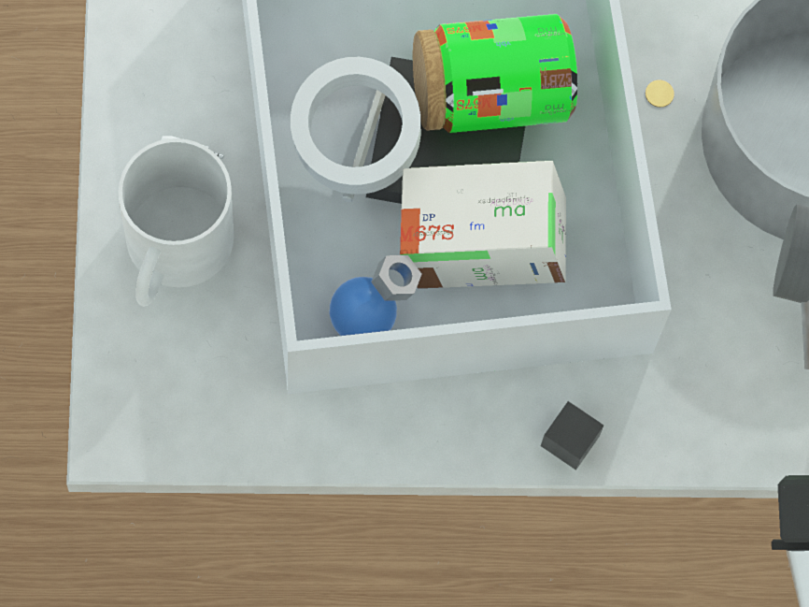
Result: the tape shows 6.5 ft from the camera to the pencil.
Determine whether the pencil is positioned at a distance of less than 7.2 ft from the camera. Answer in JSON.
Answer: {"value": true}
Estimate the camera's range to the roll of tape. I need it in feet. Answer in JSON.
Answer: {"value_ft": 6.4}
